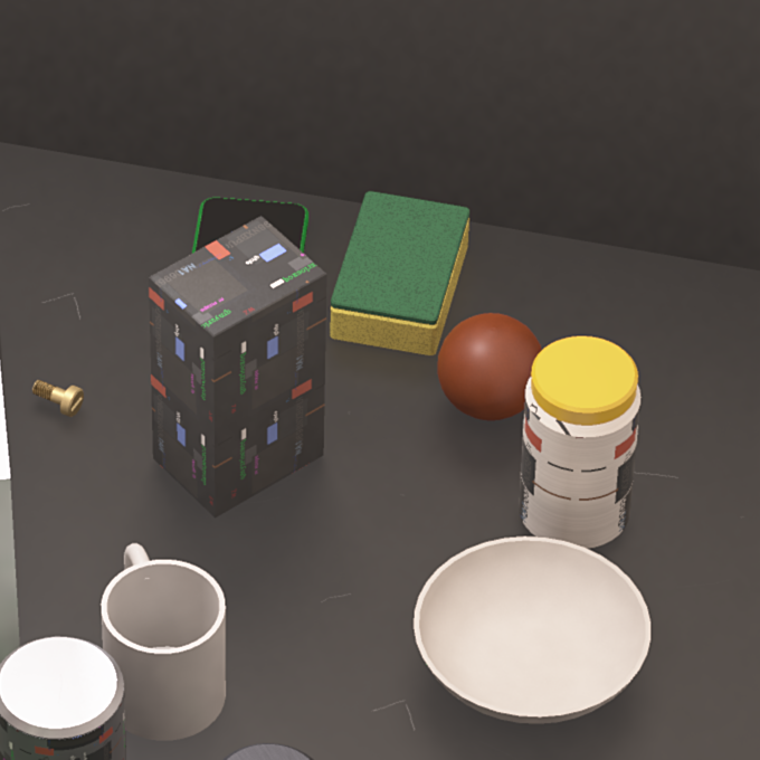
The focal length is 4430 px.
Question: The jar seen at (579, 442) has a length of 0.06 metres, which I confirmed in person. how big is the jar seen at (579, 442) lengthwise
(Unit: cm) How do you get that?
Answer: Physical size = 6.0 cm (from the question)
So the length is 6.0 cm.
